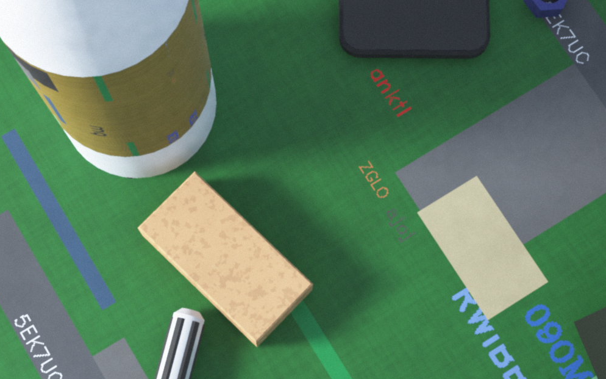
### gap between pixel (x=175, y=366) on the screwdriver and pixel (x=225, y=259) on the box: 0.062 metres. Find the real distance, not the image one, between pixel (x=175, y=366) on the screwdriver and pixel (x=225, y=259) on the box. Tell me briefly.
I'll go with the given 0.062 metres.

